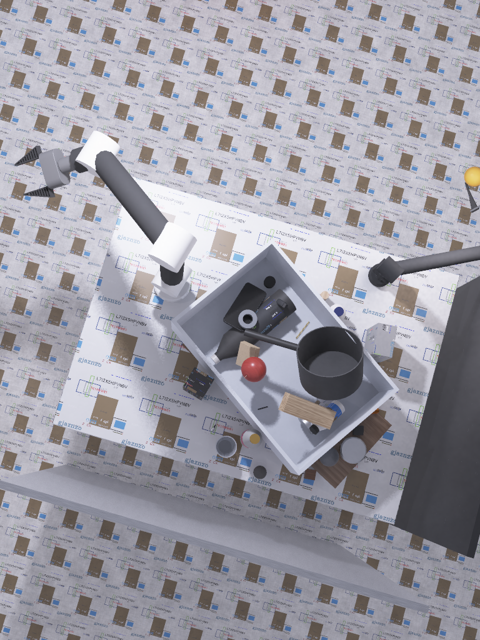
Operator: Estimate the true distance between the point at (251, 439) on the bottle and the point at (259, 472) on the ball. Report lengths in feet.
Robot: Somewhere around 0.7ft.
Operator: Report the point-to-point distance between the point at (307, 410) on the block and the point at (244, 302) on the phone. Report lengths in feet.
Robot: It comes to 1.4ft.
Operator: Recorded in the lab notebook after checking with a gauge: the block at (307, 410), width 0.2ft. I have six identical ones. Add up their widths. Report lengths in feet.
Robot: Going by the figure you gave, it's 1.2ft.
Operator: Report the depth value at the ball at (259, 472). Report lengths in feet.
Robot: 10.5ft.
